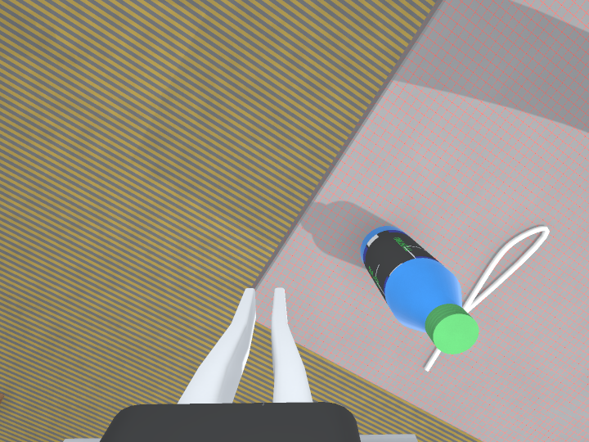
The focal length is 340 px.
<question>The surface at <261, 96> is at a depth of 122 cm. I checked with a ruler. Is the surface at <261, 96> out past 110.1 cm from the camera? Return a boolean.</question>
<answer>True</answer>
